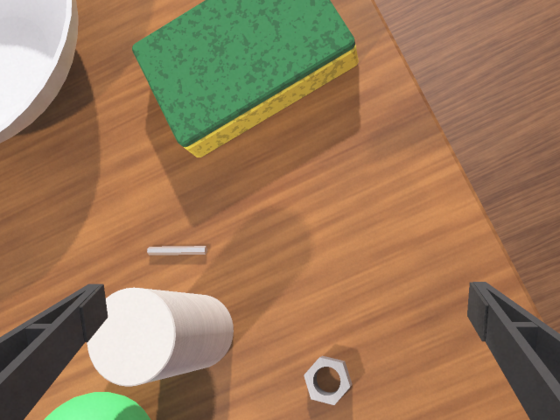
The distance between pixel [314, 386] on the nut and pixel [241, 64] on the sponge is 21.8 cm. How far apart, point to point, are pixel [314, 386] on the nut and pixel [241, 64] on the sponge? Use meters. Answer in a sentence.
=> The segment joining pixel [314, 386] on the nut and pixel [241, 64] on the sponge has a length of 0.218 metres.
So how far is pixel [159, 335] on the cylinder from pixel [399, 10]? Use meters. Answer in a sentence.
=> Taking depth into account, pixel [159, 335] on the cylinder and pixel [399, 10] are 1.463 metres apart.
